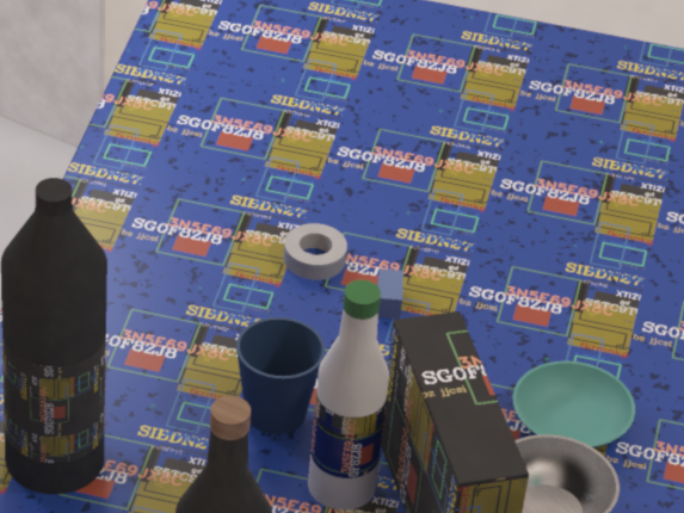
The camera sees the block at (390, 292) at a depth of 251cm.
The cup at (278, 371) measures 7cm across.
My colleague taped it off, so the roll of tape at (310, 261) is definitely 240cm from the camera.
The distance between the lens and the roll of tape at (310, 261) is 240cm.
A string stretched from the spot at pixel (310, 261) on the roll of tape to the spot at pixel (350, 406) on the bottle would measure 31cm.
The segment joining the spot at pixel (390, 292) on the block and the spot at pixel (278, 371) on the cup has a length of 15cm.
